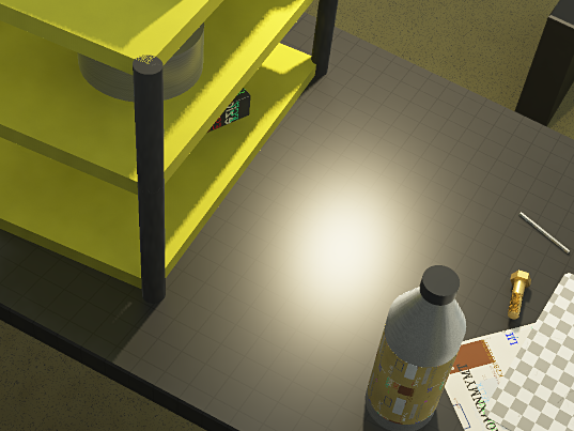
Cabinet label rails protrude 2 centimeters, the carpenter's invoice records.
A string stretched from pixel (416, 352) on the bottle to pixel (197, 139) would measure 27.8 centimeters.
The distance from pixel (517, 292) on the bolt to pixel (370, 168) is 22.2 centimeters.
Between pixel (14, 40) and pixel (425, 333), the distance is 46.2 centimeters.
